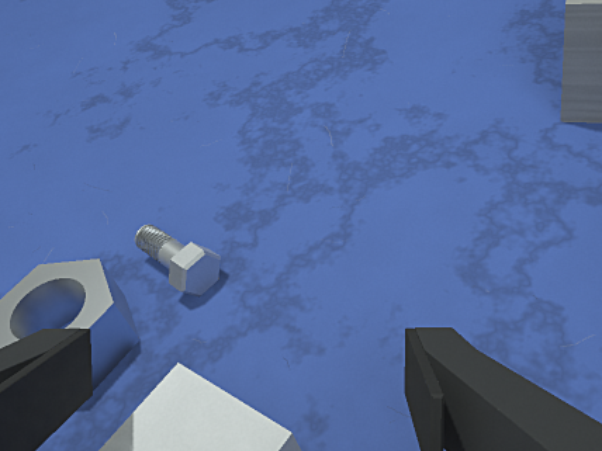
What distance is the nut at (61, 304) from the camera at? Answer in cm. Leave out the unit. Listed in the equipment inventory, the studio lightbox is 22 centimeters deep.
23.1
